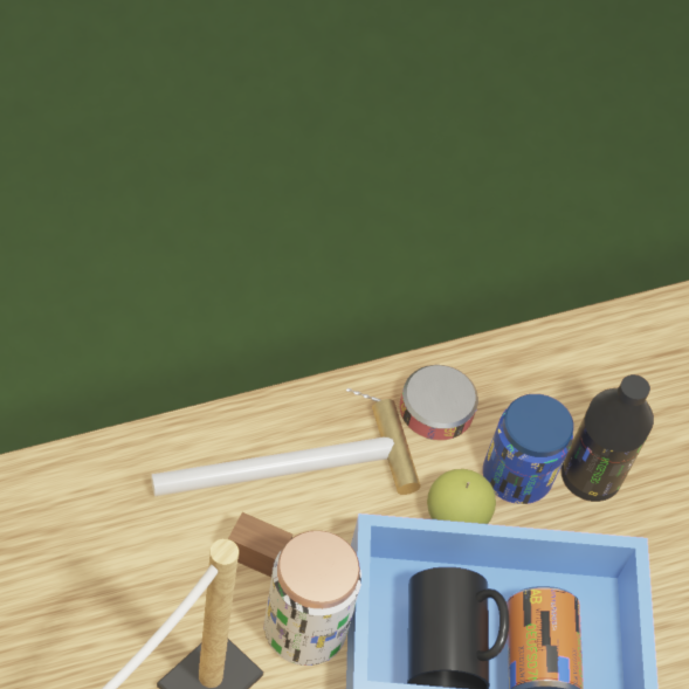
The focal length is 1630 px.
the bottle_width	7 centimeters
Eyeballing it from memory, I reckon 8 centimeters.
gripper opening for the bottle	7 centimeters
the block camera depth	173 centimeters
